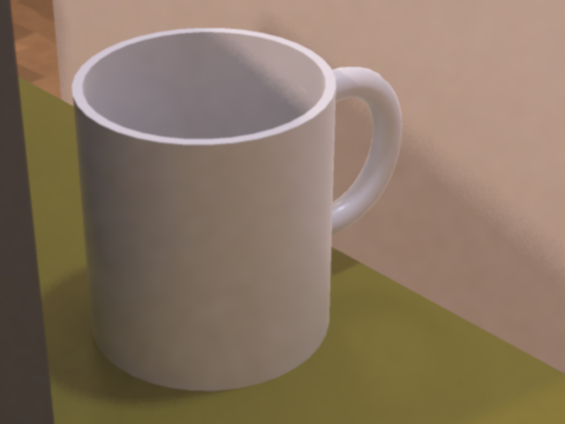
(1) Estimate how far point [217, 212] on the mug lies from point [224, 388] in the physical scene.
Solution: around 0.062 m
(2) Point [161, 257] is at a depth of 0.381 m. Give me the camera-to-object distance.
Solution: 0.381 m
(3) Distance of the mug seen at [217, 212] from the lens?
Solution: around 0.372 m
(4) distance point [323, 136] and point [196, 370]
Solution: around 0.078 m
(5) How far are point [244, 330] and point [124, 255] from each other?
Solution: around 0.041 m
